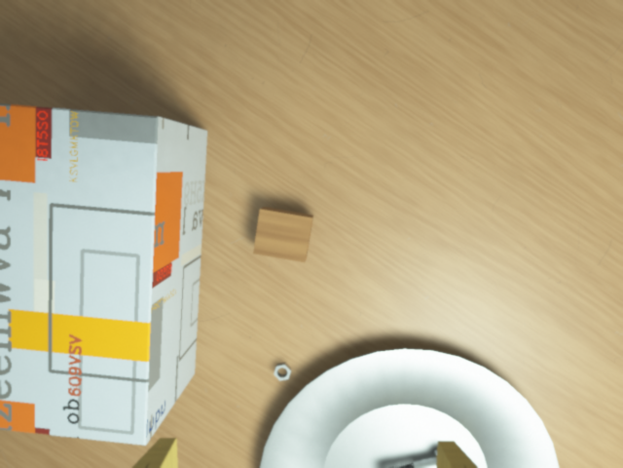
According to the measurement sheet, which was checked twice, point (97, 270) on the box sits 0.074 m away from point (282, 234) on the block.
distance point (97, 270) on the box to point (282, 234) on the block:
0.074 m
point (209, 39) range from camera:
0.203 m
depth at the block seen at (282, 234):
0.2 m
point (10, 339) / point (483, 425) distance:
0.195 m
